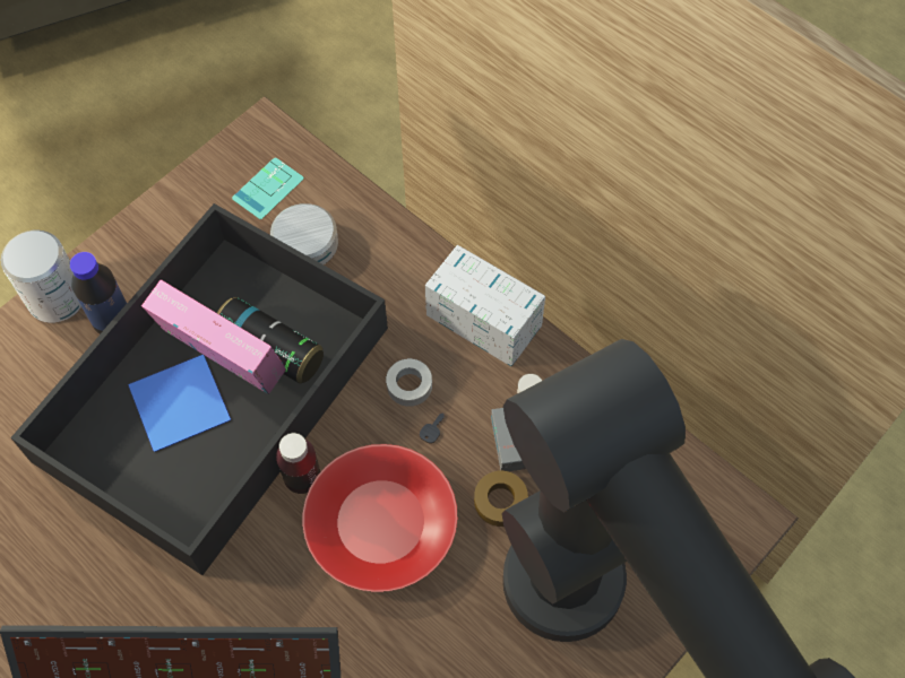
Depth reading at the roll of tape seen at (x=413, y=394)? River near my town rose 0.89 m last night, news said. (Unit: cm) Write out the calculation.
Real size ≈ 5.4 cm
Edges: (387, 383), (431, 383)
Apparent size = 431 - 387 = 44 px
Focal length ≈ 1240 px
Distance from the camera = focal length × real size / apparent size = 1240 × 5.4 / 44 = 152.2 cm
